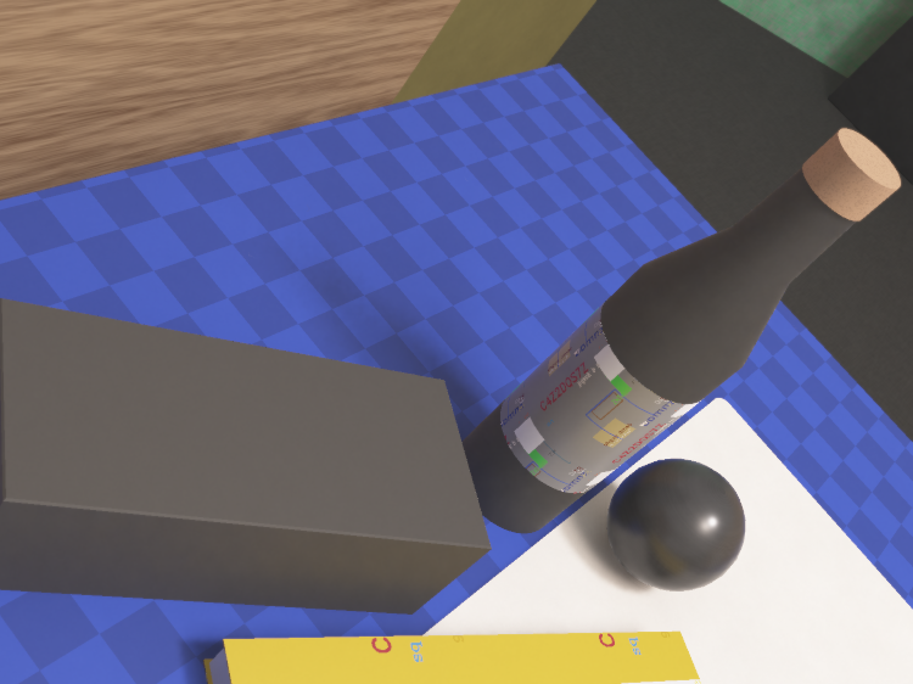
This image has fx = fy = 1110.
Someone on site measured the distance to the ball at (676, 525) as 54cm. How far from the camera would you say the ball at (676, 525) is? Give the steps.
Distance = 54.0 cm, as given
Answer: 54.0 cm
